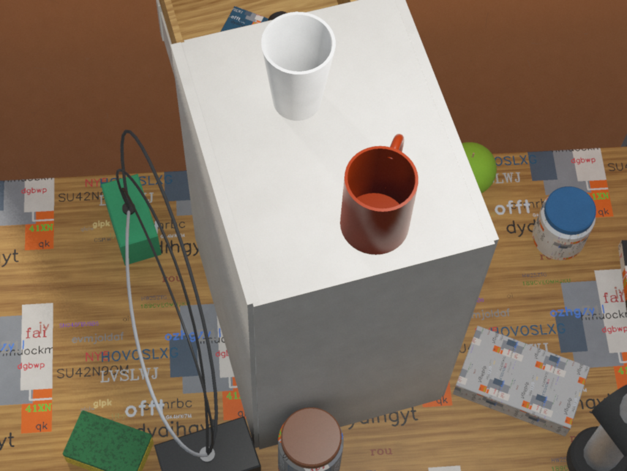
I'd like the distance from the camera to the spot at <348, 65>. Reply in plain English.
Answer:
The depth of the spot at <348, 65> is 1.44 m.
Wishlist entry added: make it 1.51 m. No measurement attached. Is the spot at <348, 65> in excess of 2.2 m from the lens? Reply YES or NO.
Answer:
NO
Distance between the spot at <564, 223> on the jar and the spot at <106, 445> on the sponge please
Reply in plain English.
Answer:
The straight-line distance between the spot at <564, 223> on the jar and the spot at <106, 445> on the sponge is 0.68 m.
